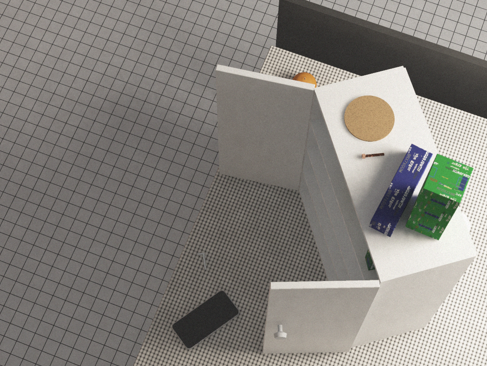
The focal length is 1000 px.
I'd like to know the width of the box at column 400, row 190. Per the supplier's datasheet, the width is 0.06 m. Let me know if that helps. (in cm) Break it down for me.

True size = 6.0 cm (given)
So the width is 6.0 cm.
